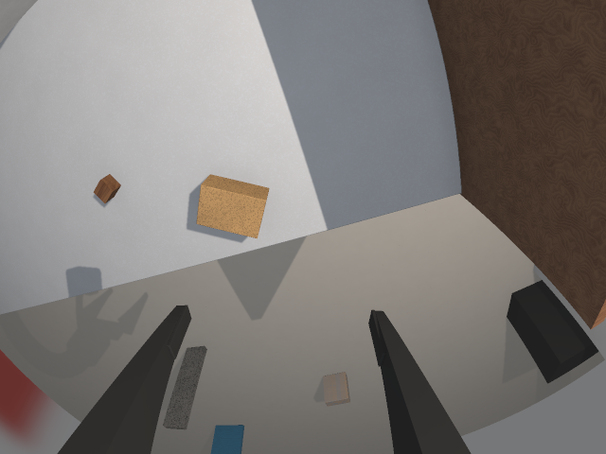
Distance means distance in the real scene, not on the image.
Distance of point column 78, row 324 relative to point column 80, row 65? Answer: About 224.5 centimetres, straight-line.
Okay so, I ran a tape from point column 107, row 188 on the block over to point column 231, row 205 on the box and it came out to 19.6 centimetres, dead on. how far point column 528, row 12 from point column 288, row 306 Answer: 154.2 centimetres
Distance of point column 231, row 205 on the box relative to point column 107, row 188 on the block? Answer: The stated value is 19.6 centimetres.
